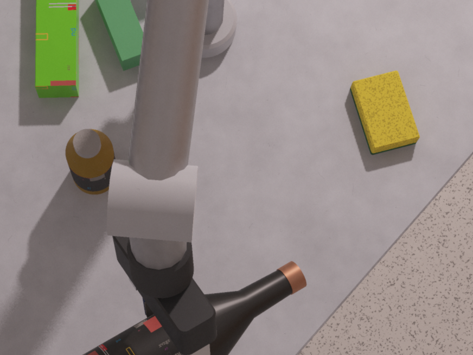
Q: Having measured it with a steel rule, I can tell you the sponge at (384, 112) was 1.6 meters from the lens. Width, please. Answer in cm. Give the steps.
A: Depth = 160.0 cm (given)
Edge pixels: (359, 120), (408, 104)
Span in the image = sqrt((408 - 359)^2 + (120 - 104)^2) = 52 px
Focal length: about 1170 px
Actual span = depth * span in the image / focal length = 160.0 * 52 / 1170 = 7.1 cm
